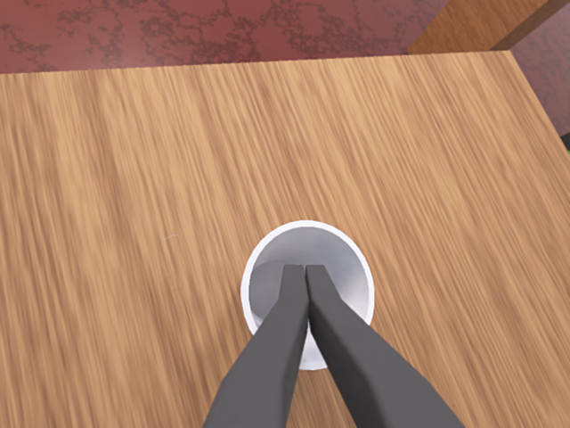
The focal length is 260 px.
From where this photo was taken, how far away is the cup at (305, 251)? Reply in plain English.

Looks like 174 mm.

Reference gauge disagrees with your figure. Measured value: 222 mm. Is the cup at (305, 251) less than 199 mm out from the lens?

No

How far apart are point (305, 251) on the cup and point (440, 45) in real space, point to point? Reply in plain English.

2394 mm

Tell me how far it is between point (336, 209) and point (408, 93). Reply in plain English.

Straight line: 237 mm.

